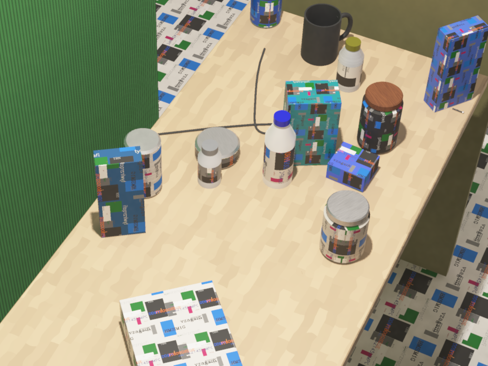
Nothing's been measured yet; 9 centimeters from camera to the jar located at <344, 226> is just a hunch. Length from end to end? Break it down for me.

Distance from the camera ≈ 193.3 cm
Edge pixels: (340, 262), (349, 190)
Size in the image = √((349 - 340)² + (262 - 190)²) = 73 px
Focal length ≈ 1130 px
Actual size = distance from the camera · size in the image / focal length = 193.3 · 73 / 1130 = 12.5 cm
